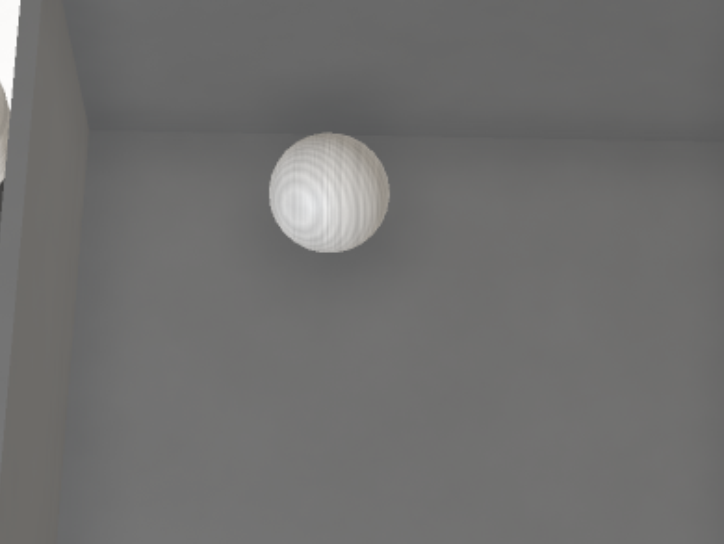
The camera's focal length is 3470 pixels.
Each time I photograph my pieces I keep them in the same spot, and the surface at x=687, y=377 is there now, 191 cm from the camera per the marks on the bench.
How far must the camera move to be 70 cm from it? 121 cm.
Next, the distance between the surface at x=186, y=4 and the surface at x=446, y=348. Roughly 24 cm.
